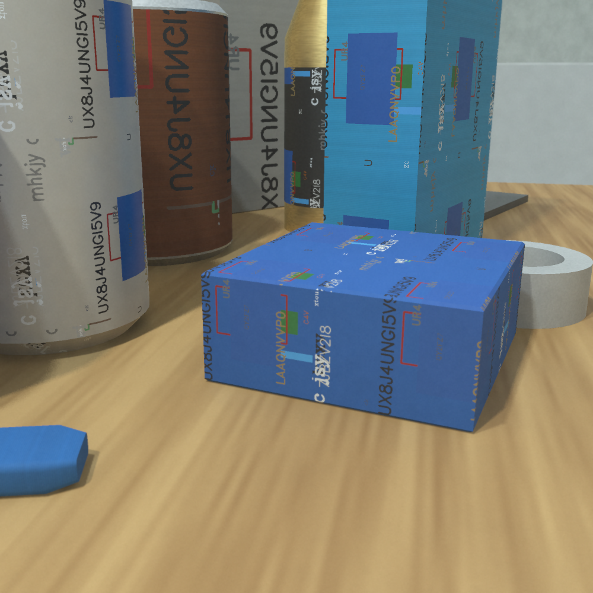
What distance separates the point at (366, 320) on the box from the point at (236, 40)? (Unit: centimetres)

28.4

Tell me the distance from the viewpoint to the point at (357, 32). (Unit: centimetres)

25.6

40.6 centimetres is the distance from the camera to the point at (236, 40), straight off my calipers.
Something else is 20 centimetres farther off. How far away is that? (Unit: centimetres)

60.6

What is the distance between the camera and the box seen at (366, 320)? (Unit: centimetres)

17.2

